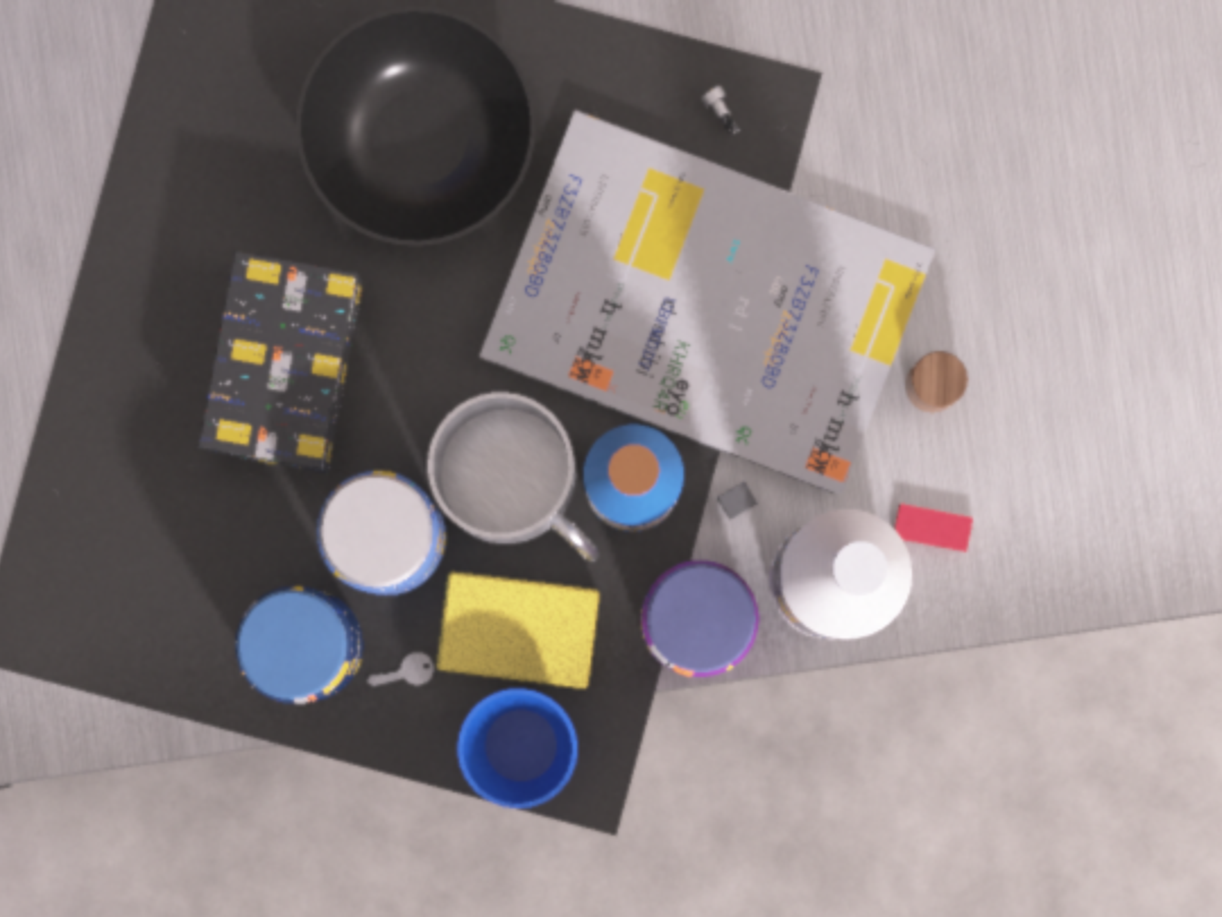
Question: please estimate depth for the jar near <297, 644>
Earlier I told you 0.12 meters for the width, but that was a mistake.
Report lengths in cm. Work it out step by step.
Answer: Physical size ≈ 7.7 cm
Edges: (236, 645), (360, 645)
Apparent size = 360 - 236 = 124 px
Focal length ≈ 3580 px
Depth = focal length × physical size / apparent size = 3580 × 7.7 / 124 = 222.3 cm
